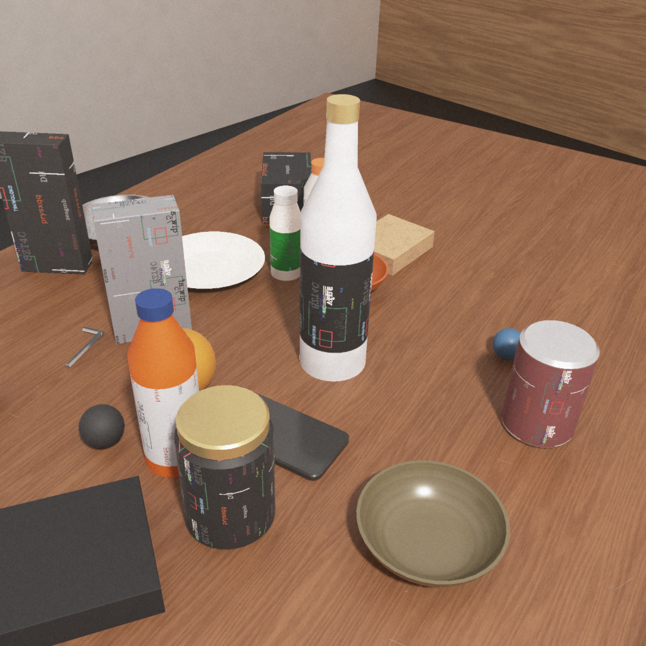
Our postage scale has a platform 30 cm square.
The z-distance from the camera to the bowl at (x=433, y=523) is 62.8 cm.
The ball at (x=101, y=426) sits 67 cm from the camera.
